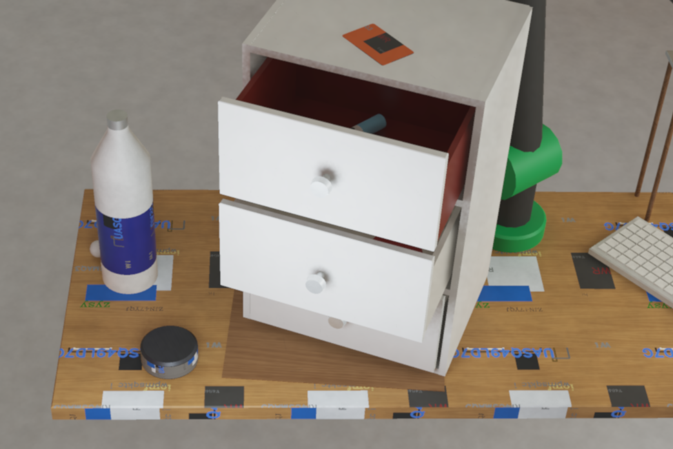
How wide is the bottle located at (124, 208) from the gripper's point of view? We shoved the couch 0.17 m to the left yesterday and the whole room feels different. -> 0.09 m
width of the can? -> 0.08 m
